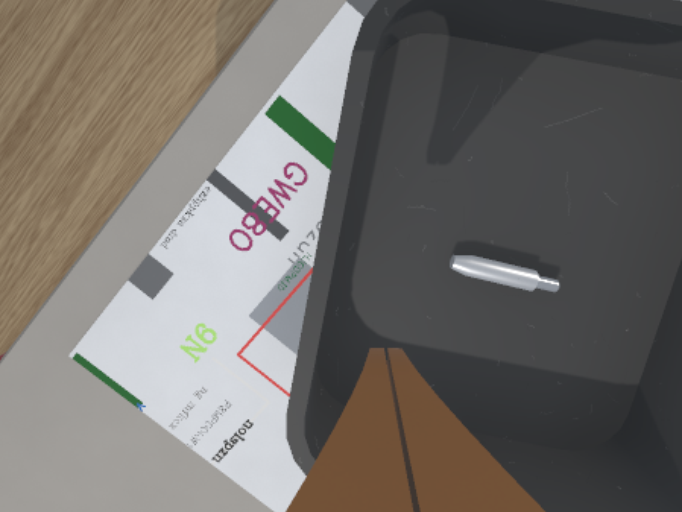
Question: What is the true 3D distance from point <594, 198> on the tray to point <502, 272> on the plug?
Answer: 5.2 cm.

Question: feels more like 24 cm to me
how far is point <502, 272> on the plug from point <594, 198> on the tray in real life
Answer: 5.2 cm.

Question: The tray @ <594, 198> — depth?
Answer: 16.4 cm.

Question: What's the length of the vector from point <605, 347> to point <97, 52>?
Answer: 100.2 cm.

